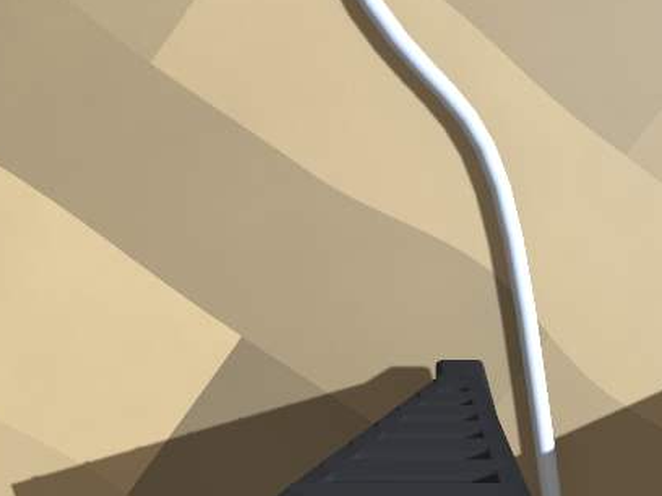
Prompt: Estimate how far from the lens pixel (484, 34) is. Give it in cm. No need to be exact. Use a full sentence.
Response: The distance from the camera to pixel (484, 34) is 15 cm.

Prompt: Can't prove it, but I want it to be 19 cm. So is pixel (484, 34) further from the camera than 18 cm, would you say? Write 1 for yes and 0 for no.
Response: 0

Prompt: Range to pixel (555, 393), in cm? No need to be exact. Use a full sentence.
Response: Pixel (555, 393) sits 16 cm from the camera.

